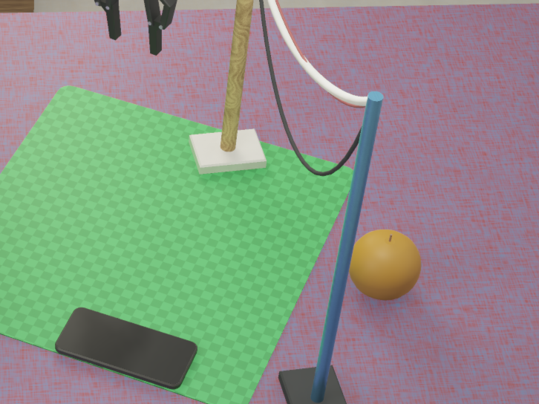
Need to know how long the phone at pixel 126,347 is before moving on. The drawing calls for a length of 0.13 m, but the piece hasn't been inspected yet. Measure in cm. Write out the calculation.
Depth ~ 194.9 cm
Edges: (64, 327), (188, 367)
Span in the image = sqrt((188 - 64)**2 + (367 - 327)**2) = 130 px
Focal length ~ 1740 px
Real span = depth * span in the image / focal length = 194.9 * 130 / 1740 = 14.6 cm
